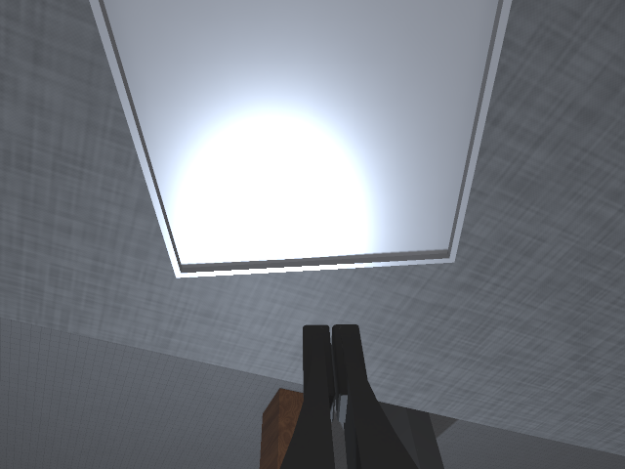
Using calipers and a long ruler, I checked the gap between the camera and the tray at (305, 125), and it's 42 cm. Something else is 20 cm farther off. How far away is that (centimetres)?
62

